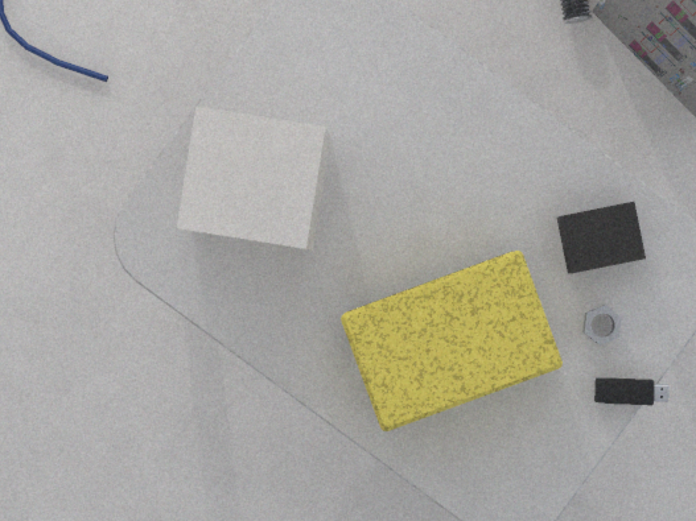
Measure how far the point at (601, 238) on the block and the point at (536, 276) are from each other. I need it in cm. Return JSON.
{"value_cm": 3.6}
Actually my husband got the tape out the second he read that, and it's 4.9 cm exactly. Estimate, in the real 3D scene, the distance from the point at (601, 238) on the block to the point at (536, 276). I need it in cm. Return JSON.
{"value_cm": 4.9}
